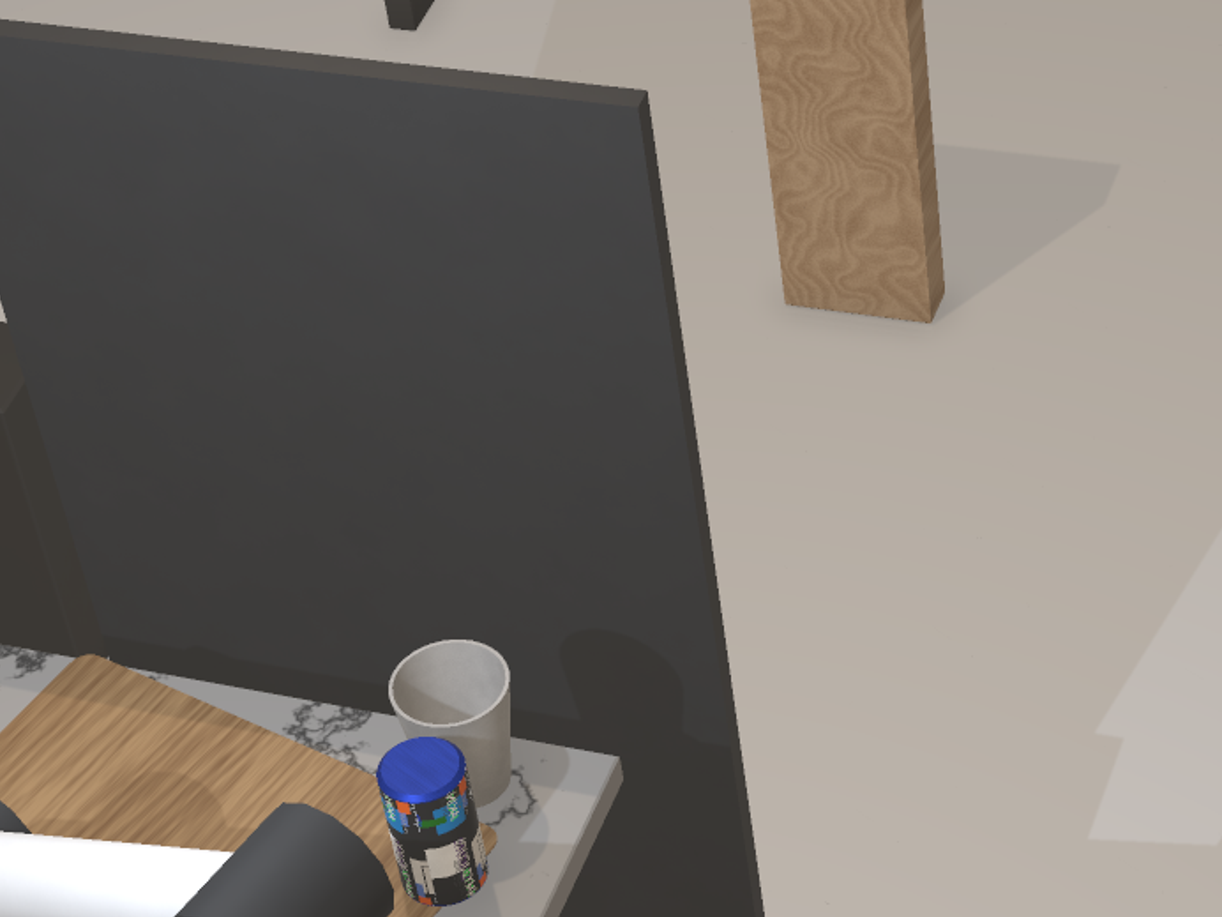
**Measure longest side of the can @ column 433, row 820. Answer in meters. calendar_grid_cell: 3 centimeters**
The span of the can @ column 433, row 820 along its longest direction is 0.13 m.

